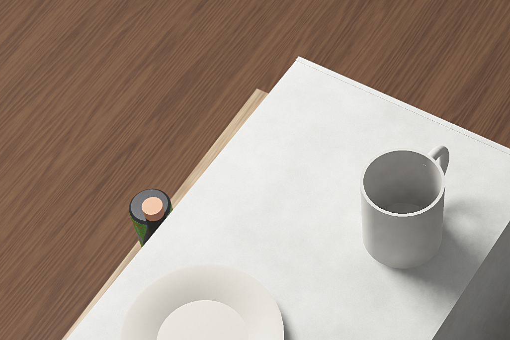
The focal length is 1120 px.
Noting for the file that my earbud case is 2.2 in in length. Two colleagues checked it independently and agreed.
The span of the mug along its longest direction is 5 in.
